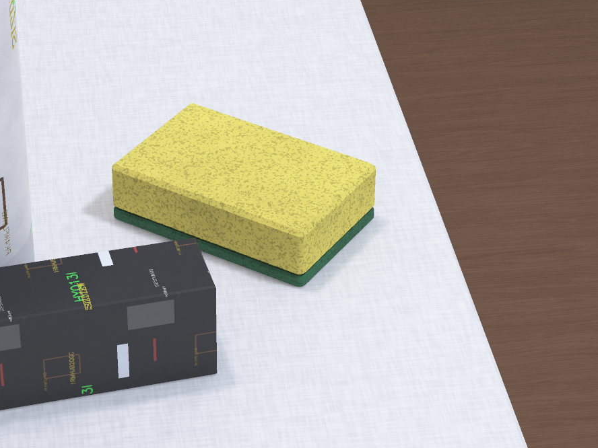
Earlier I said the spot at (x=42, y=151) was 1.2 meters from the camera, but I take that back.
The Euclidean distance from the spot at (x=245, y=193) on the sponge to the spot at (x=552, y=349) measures 1.4 meters.
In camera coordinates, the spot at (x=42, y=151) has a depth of 0.99 meters.
